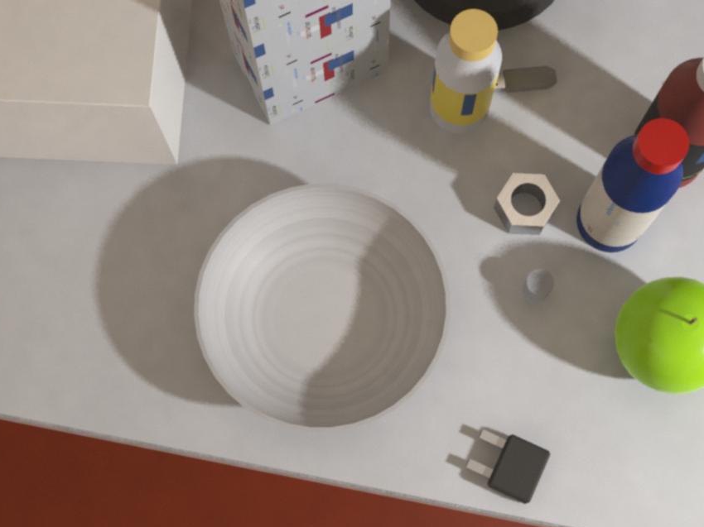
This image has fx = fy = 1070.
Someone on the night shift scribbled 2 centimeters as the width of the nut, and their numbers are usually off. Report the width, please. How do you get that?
Distance from the camera ≈ 74.9 cm
Opposite edges: (503, 189), (549, 218)
Span in pixels = √((549 − 503)² + (218 − 189)²) = 54 px
True span = distance from the camera × span in pixels / focal length = 74.9 × 54 / 1070 = 3.8 cm
